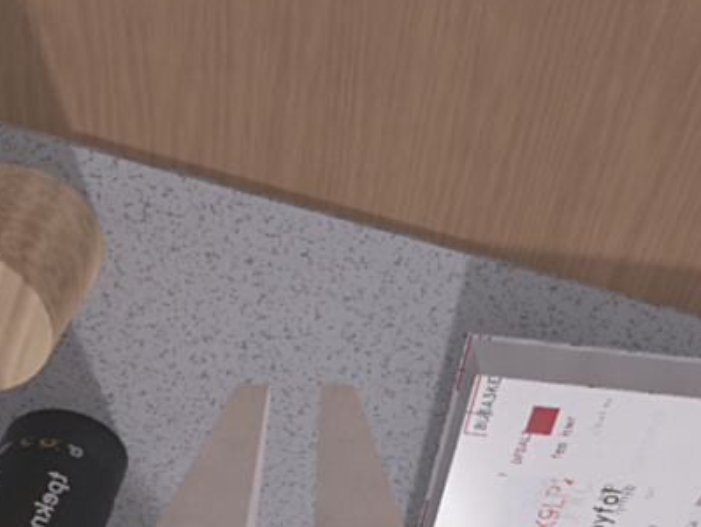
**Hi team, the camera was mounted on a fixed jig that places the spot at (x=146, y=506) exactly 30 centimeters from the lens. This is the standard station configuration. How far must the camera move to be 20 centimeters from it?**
10 centimeters

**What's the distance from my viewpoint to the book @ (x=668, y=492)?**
~25.7 centimeters

